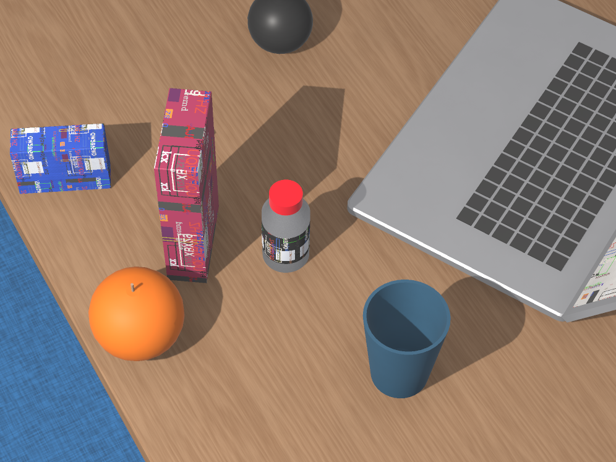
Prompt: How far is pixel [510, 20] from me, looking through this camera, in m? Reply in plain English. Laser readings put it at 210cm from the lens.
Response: The distance from the camera to pixel [510, 20] is 2.1 m.

